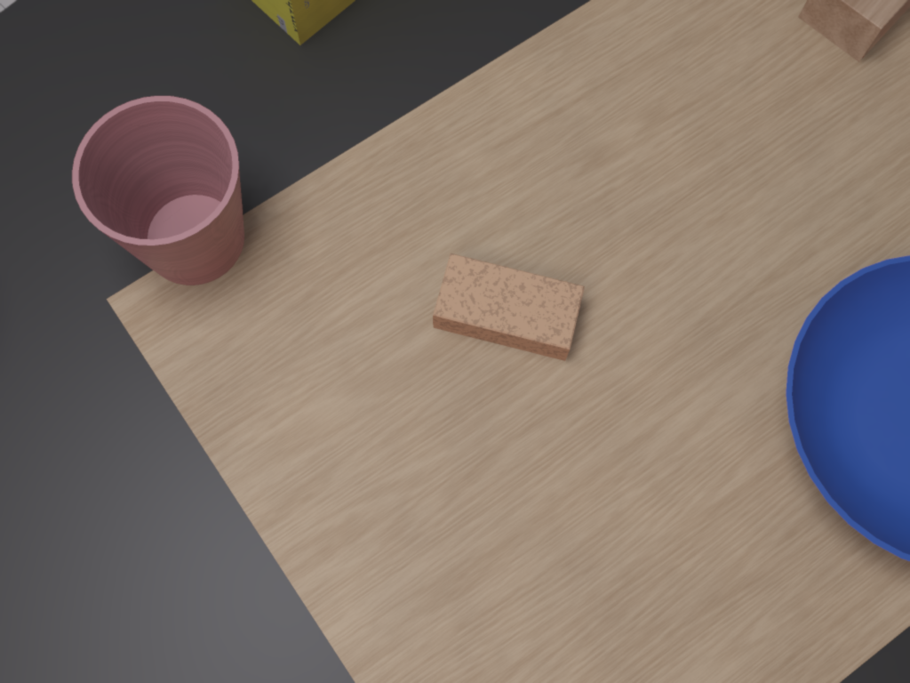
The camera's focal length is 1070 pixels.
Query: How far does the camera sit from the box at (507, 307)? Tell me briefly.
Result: Maybe 56.4 cm.
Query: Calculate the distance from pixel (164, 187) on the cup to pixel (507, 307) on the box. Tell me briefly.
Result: Roughly 20.1 cm.
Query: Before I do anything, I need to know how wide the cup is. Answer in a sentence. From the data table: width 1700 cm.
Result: I think there's been a mix-up: it looks like 9.4 cm, not 1700 cm.
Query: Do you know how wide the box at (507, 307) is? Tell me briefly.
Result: Something like 4 cm.
